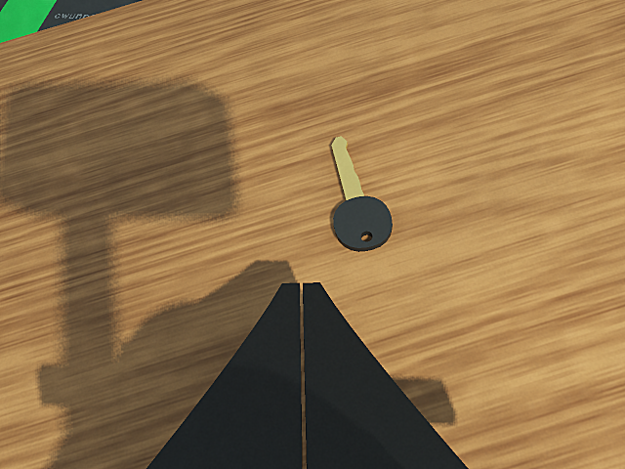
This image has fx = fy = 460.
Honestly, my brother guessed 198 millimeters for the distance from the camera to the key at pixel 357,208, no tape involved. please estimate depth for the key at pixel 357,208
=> 161 millimeters
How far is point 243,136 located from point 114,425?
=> 114 millimeters
